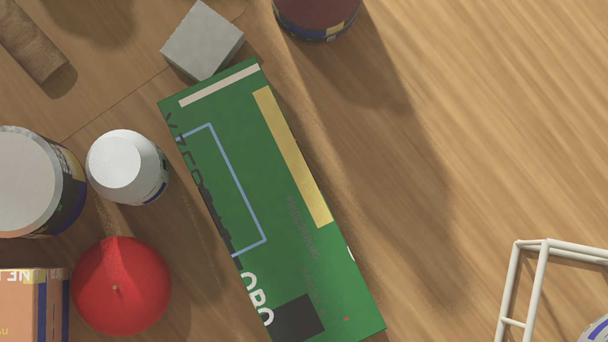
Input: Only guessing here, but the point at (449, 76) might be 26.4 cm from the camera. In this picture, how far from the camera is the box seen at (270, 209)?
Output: Looks like 104.8 cm.
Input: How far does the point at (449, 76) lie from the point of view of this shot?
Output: 112.5 cm from the camera.
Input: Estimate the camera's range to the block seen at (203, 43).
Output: The camera is 109 cm from the block seen at (203, 43).
